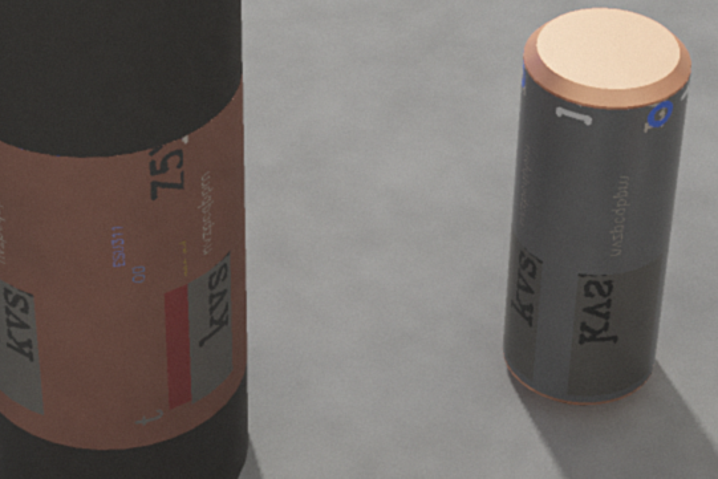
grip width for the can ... 5.2 cm
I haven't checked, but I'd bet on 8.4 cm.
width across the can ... 5.2 cm
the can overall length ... 13.9 cm
